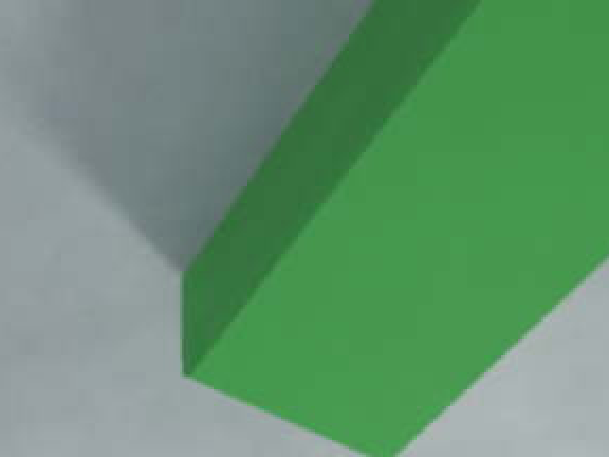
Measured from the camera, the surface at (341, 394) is 176 mm away.
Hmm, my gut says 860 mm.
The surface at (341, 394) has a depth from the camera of 176 mm.
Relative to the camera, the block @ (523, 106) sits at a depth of 147 mm.
